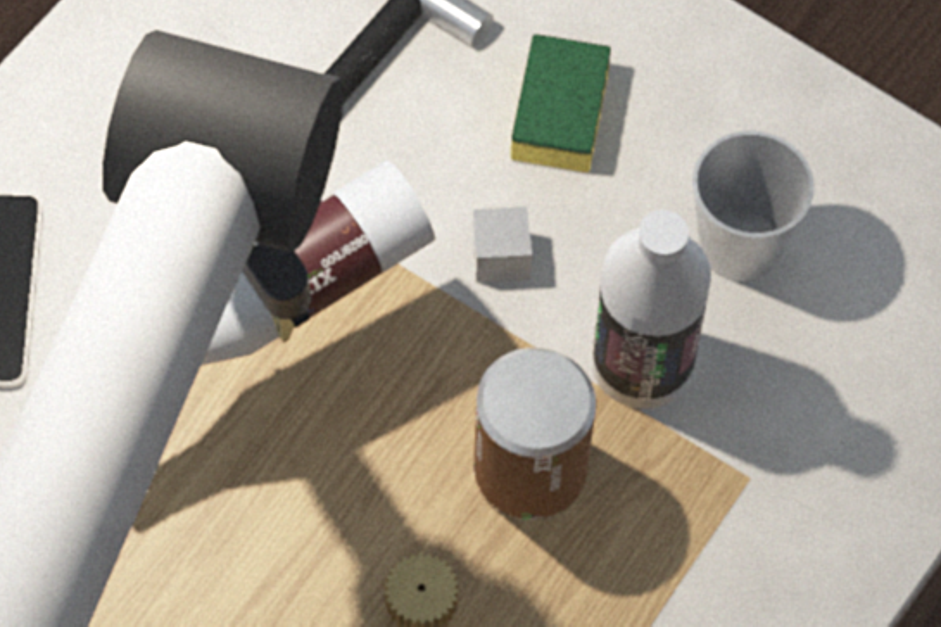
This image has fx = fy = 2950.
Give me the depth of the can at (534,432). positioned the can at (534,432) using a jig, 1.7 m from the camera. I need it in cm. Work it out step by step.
Depth = 170.0 cm (given)
Answer: 170.0 cm
